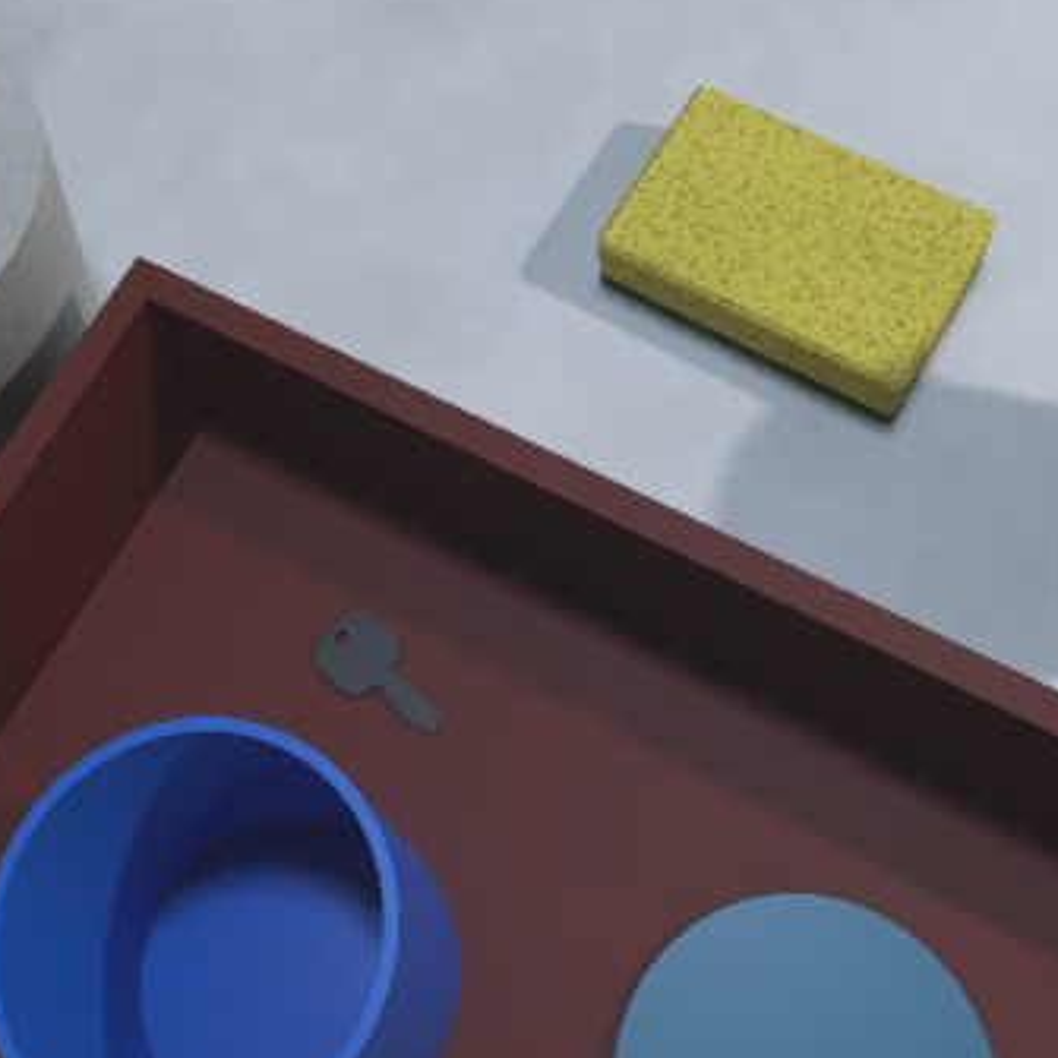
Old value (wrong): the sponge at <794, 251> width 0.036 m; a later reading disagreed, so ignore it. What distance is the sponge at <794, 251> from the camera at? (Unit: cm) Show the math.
Actual span ≈ 6.9 cm
Edge pixels: (739, 353), (840, 146)
Apparent span = sqrt((840 - 739)^2 + (353 - 146)^2) = 230 px
Focal length ≈ 1660 px
Distance = focal length * actual span / apparent span = 1660 * 6.9 / 230 = 49.8 cm
